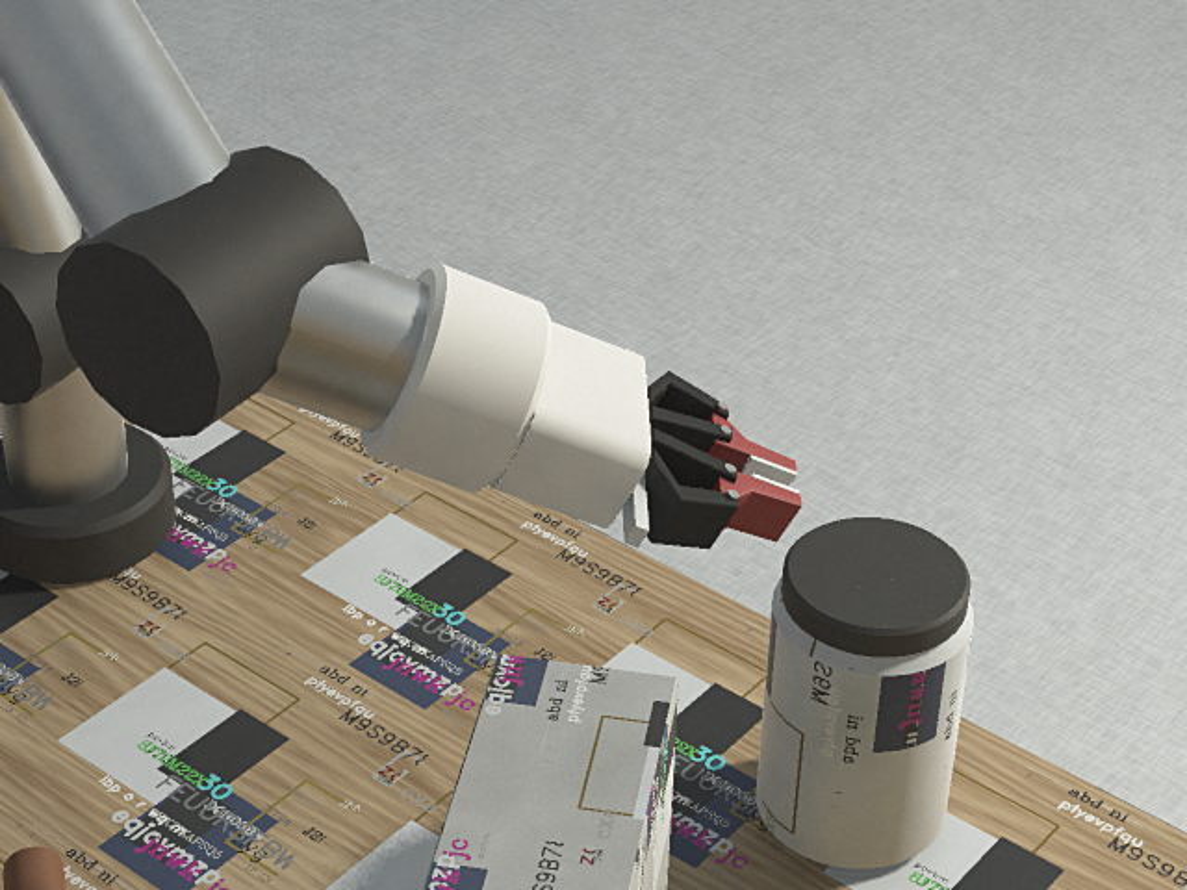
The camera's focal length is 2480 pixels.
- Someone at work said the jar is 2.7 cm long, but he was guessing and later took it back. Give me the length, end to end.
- 15 cm
